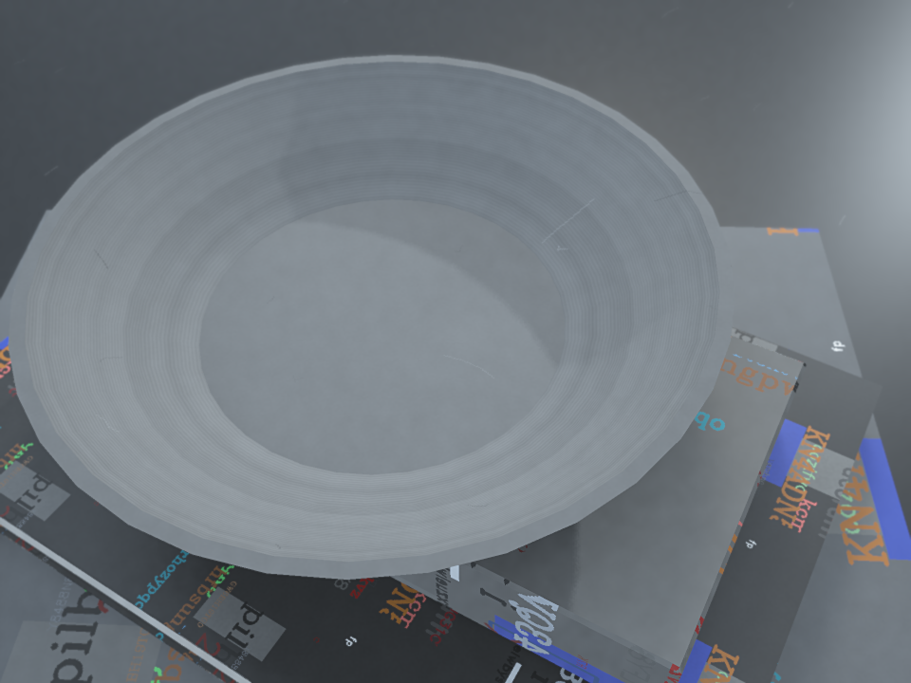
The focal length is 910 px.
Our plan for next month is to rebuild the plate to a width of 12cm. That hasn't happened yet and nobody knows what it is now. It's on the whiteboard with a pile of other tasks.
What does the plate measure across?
14.1cm

